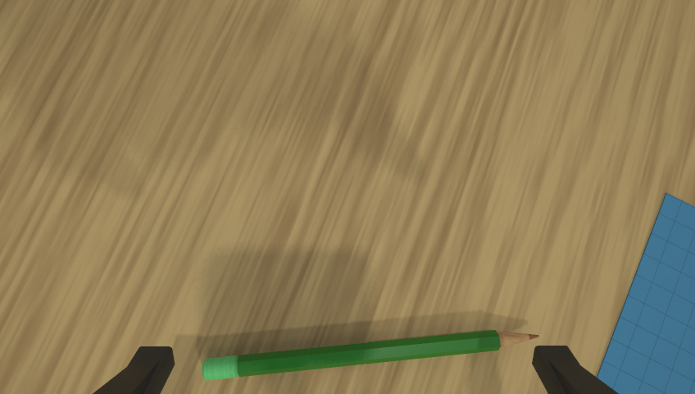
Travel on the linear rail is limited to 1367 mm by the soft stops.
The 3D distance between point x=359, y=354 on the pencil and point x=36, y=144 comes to 161 mm.
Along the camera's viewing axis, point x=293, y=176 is 201 mm out.
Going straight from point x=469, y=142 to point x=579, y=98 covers 57 mm.
